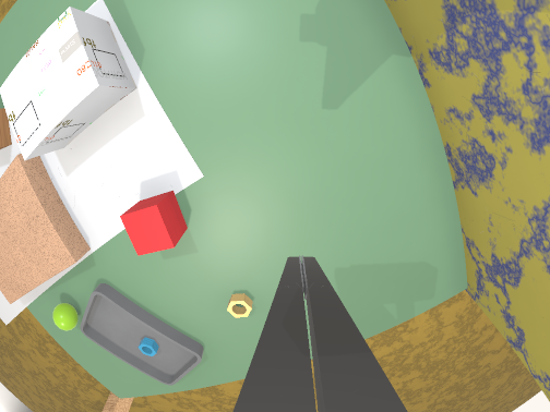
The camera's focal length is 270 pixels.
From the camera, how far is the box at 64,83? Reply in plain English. The camera is 15.9 cm from the box at 64,83.
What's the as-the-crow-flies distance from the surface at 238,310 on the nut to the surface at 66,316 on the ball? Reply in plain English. ~26.5 cm
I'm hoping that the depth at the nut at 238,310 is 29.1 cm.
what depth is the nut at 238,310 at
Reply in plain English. Roughly 30.4 cm from the viewpoint.
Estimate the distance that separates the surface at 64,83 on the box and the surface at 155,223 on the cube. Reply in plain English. I get 14.8 cm.
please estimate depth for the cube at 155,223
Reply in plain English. I'd say 22.6 cm.
